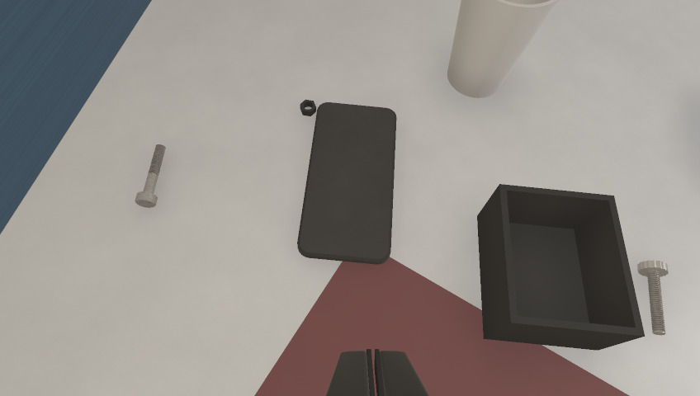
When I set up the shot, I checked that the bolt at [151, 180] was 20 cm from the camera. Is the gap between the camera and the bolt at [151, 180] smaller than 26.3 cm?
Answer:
yes
